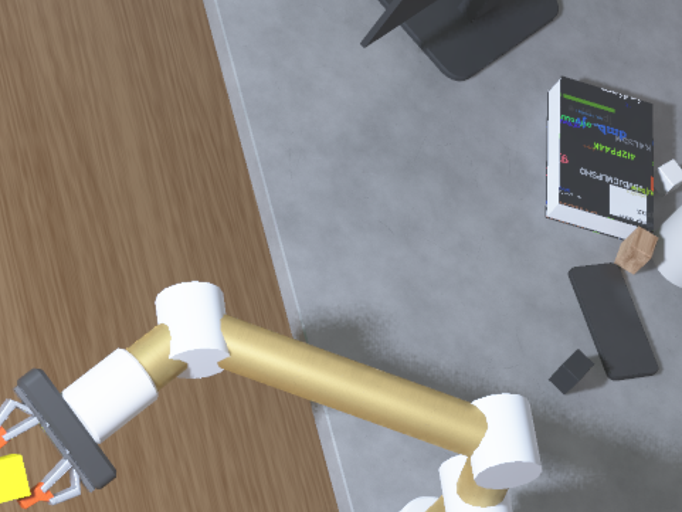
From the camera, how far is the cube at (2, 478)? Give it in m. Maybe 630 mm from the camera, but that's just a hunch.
2.84 m
